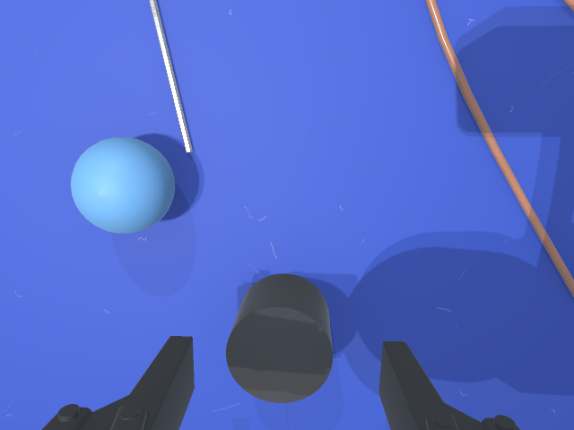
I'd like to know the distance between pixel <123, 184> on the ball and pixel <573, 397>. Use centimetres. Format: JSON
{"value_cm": 23.2}
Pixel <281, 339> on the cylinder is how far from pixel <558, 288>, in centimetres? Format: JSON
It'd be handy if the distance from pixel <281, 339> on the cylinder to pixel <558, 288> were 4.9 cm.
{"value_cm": 13.2}
